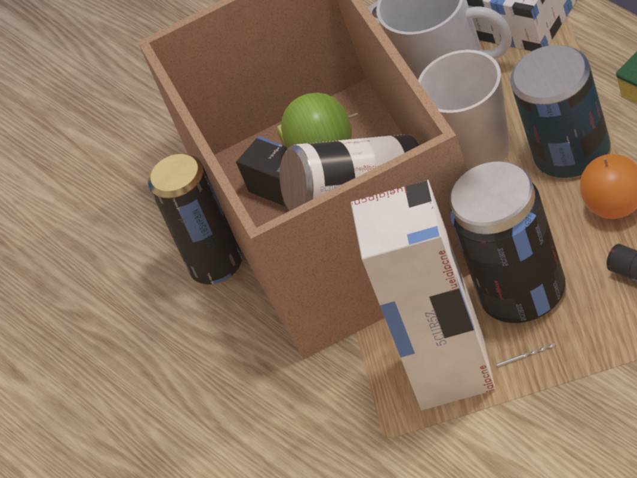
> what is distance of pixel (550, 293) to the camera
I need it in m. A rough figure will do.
roughly 2.3 meters
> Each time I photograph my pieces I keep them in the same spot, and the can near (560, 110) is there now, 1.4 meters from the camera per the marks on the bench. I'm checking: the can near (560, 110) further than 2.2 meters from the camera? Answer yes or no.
no
